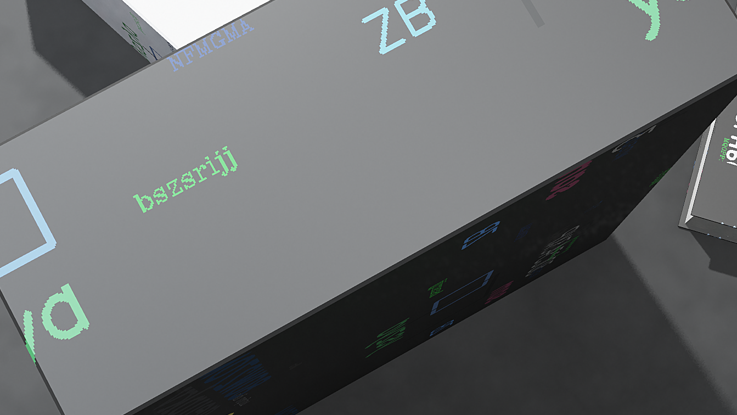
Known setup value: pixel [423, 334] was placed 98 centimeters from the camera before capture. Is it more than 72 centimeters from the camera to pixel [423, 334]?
Yep.

